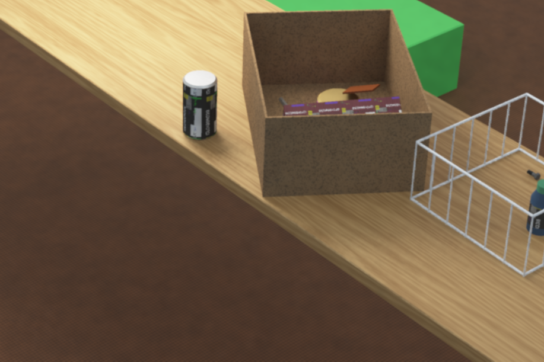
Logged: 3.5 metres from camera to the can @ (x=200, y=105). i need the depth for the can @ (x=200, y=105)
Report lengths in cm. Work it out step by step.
Distance = 350.0 cm (as stated)
There's nothing to calculate: the depth is 350.0 cm.
